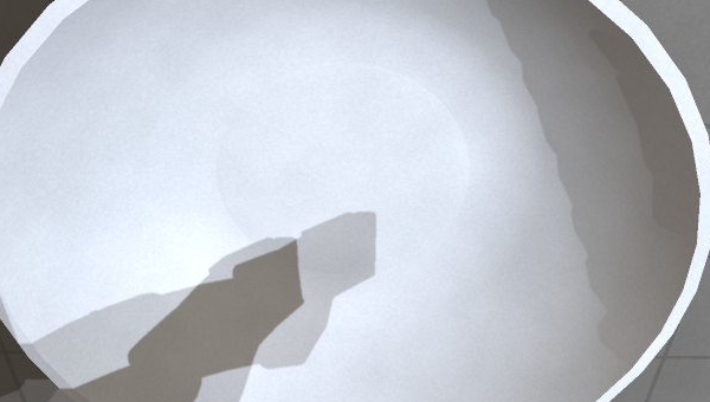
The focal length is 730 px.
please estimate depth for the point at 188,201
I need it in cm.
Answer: 19.1 centimeters.
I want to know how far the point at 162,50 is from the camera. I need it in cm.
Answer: 15.5 centimeters.
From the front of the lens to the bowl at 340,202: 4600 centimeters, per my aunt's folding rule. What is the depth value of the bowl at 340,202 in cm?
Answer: That 4600 centimeters doesn't fit this picture. I'd estimate 19.3 centimeters.
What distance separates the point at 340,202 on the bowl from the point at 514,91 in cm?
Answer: 5.4 centimeters.
